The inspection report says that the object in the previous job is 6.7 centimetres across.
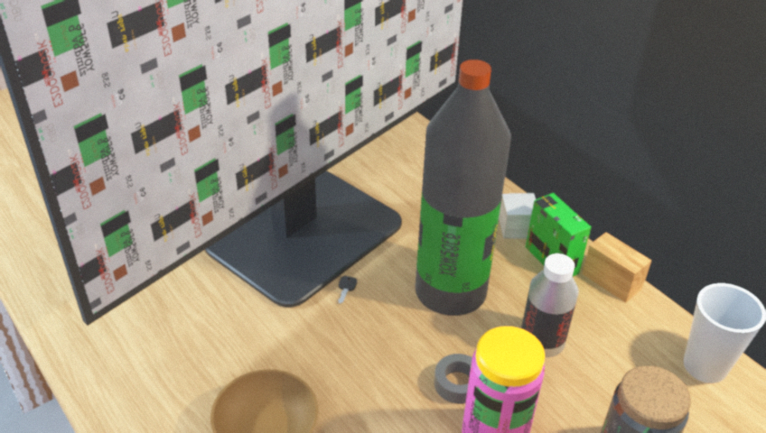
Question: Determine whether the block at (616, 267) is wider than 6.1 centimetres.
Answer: yes

